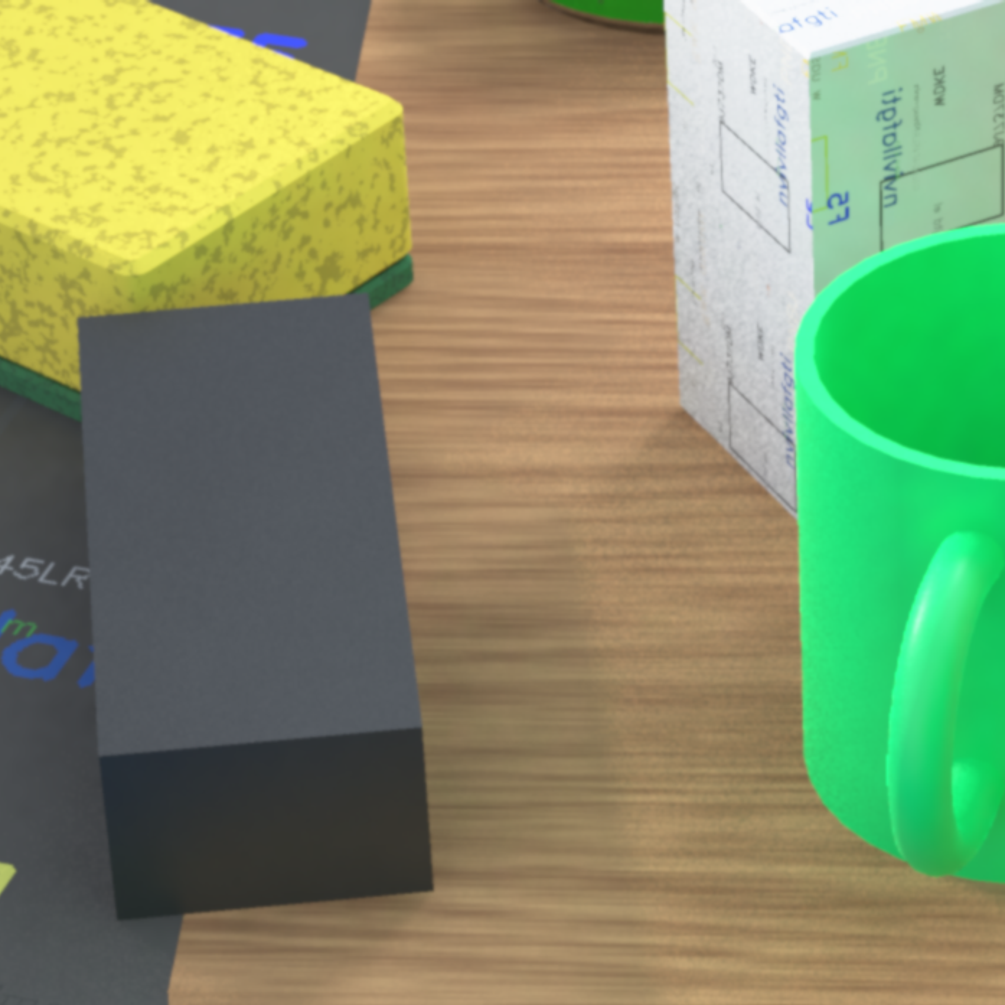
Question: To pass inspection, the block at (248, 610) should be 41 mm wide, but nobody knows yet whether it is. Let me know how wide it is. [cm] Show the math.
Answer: Depth: about 96.0 cm
Endpoints: (93, 619), (405, 591)
Span in pixels = sqrt((405 - 93)^2 + (619 - 591)^2) = 313 px
Focal length: about 5930 px
Actual span = depth * span in pixels / focal length = 96.0 * 313 / 5930 = 5.1 cm
